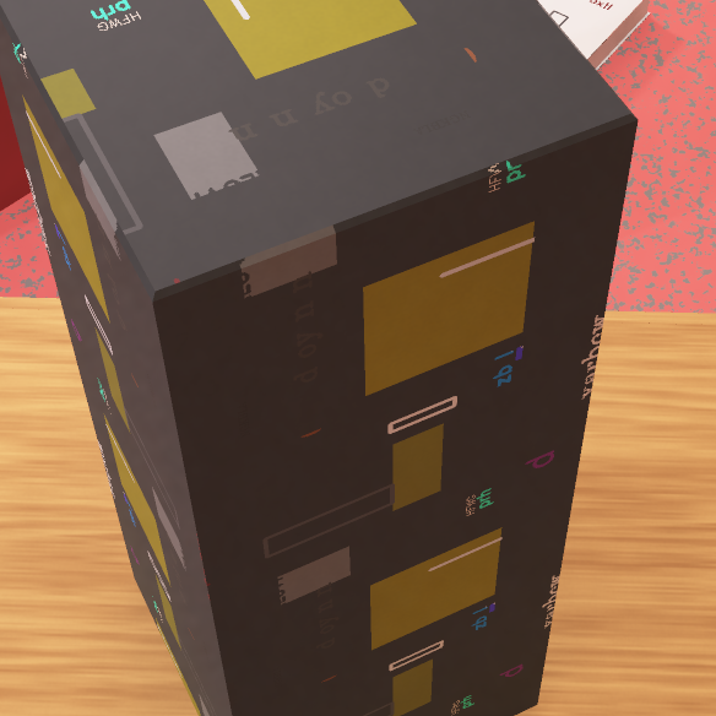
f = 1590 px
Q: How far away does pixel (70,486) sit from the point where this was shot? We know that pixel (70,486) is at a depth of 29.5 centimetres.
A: 29.5 centimetres.
